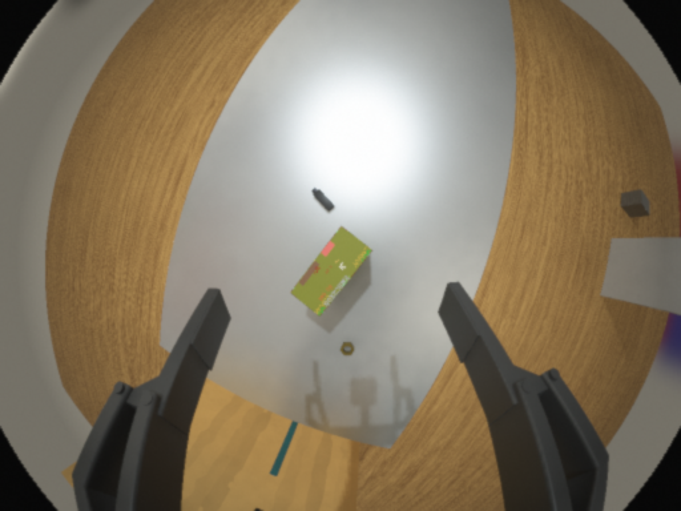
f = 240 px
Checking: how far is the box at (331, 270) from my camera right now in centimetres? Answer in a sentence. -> It's roughly 25.7 centimetres from the lens.
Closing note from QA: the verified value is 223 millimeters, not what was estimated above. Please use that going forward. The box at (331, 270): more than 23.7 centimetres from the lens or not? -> no
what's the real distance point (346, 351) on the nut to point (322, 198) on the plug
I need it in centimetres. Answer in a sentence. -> I get 20.3 centimetres.
